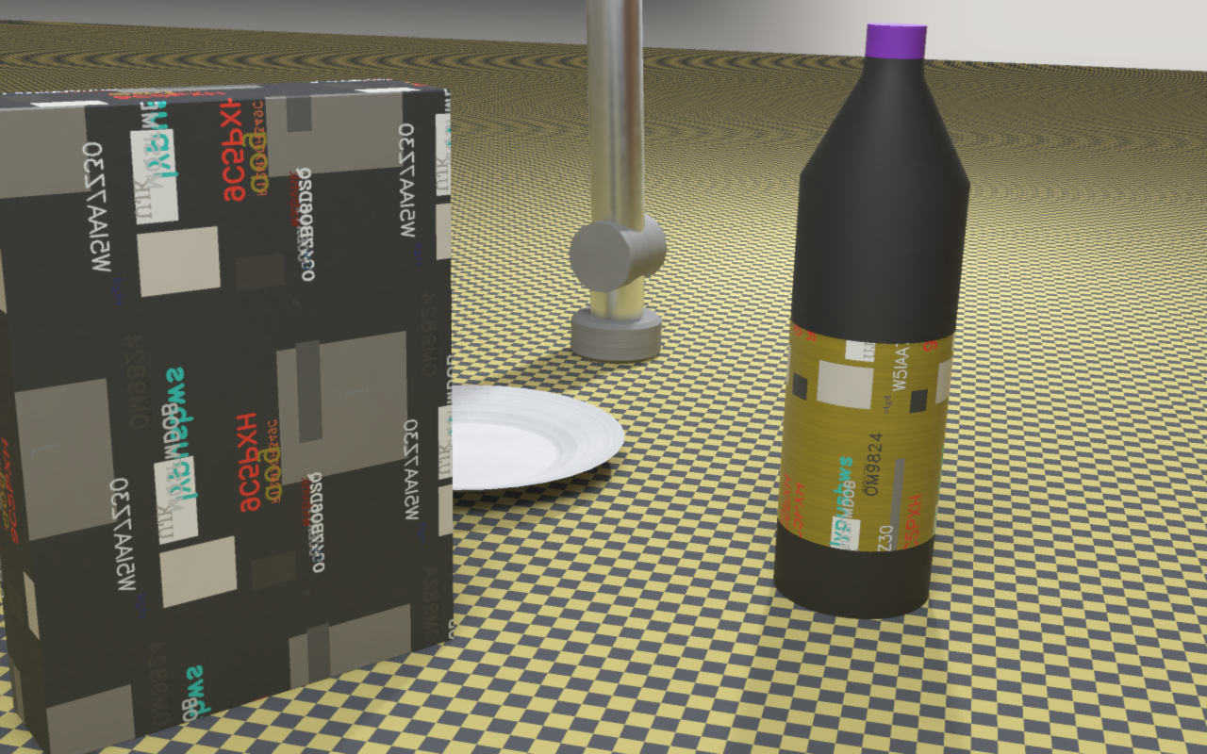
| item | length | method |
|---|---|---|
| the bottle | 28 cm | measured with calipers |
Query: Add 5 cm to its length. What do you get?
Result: 33 cm
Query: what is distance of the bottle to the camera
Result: roughly 64.5 cm
